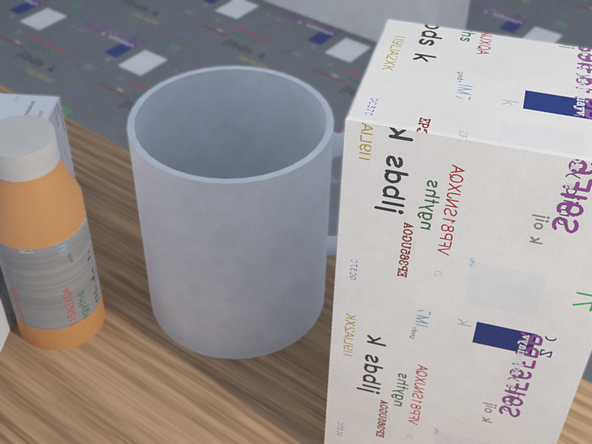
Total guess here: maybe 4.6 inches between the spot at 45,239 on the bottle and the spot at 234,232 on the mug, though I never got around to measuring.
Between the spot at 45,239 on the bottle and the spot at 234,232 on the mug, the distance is 3.3 inches.
